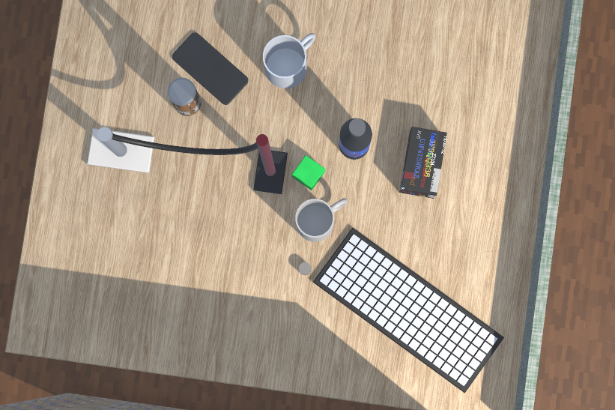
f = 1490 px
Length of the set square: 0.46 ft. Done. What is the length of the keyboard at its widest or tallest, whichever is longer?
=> 1 ft
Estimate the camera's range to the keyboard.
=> 9 ft
